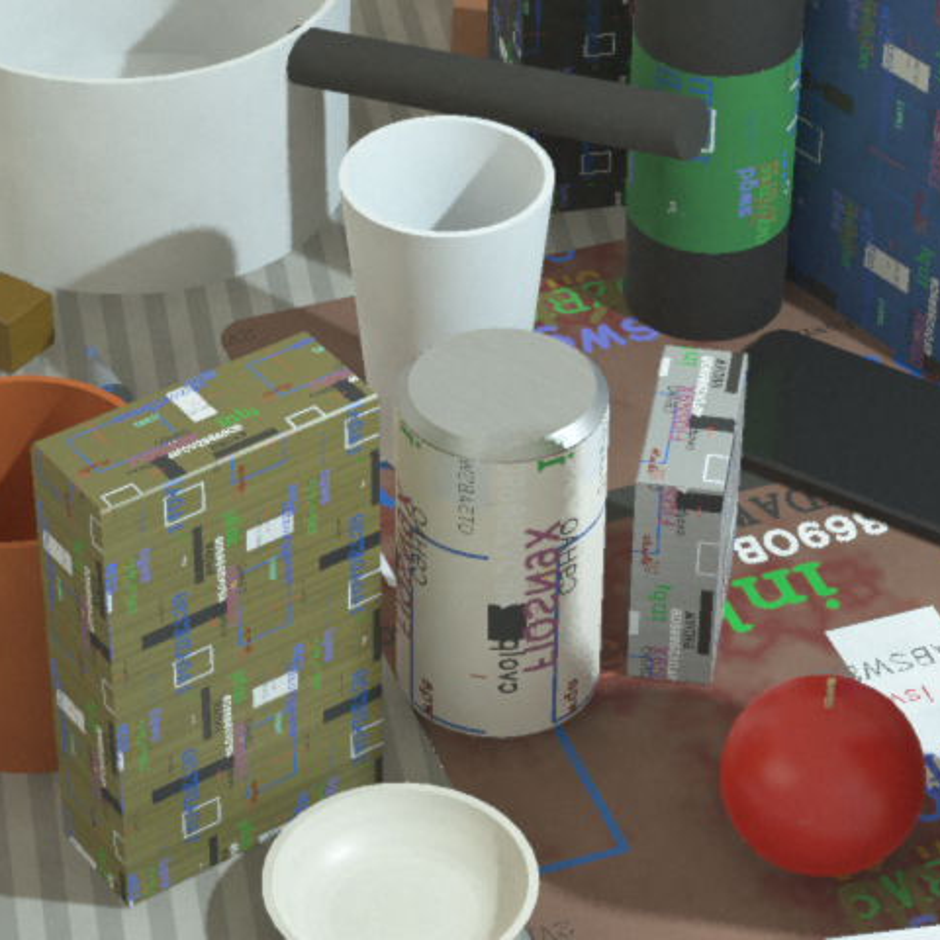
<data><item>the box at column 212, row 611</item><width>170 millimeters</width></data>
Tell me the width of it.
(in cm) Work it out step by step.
True span = 17.0 cm, as given
Answer: 17.0 cm
